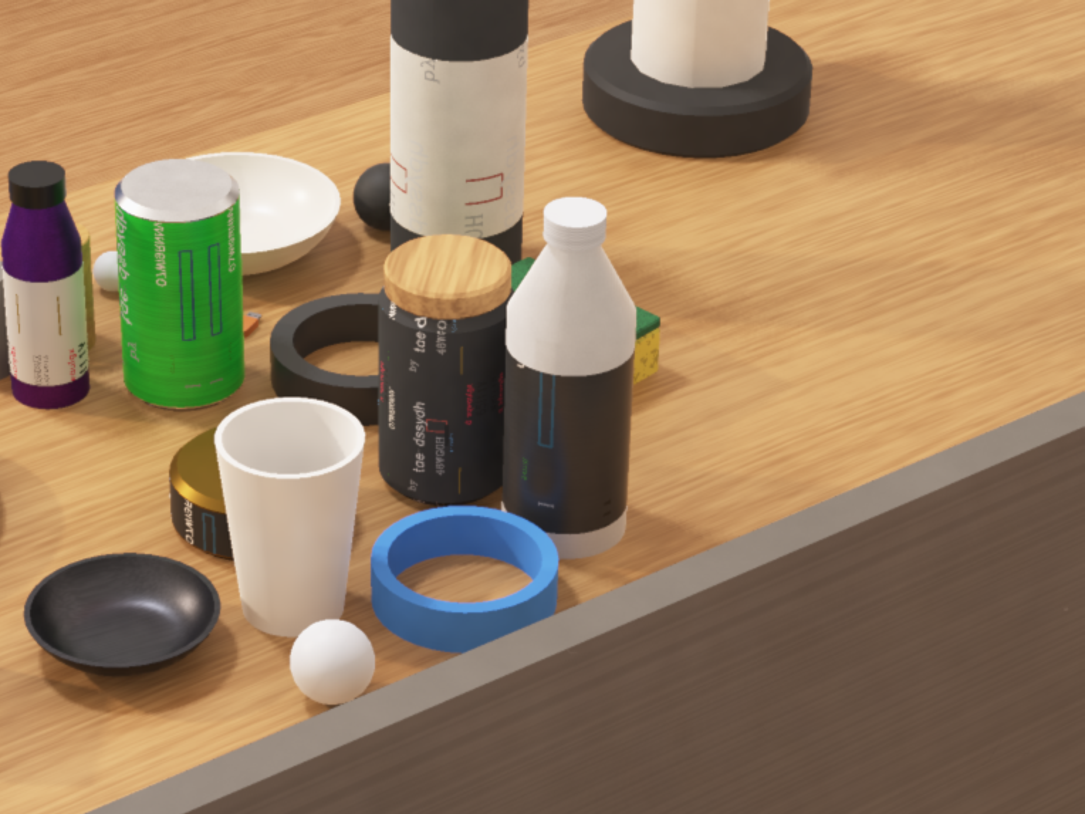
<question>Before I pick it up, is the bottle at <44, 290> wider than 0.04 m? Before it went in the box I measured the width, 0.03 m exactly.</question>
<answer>no</answer>
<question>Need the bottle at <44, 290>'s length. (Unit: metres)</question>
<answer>0.1 m</answer>
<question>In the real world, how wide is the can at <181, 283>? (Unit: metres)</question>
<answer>0.05 m</answer>
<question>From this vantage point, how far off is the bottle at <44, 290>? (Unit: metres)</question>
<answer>1.24 m</answer>
